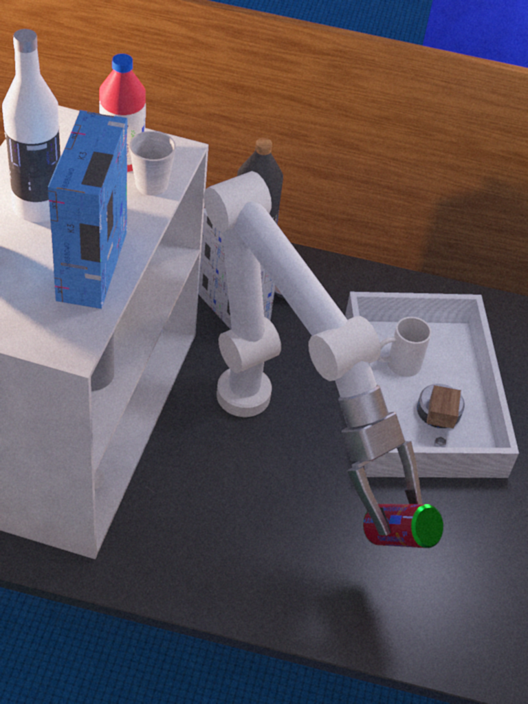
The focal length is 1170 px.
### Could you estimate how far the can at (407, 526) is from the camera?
Approximately 177 cm.

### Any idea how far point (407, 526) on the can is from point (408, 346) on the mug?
roughly 49 cm

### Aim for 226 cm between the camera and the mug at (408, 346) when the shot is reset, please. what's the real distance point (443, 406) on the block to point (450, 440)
Close to 8 cm.

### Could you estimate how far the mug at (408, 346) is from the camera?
Its depth is about 217 cm.

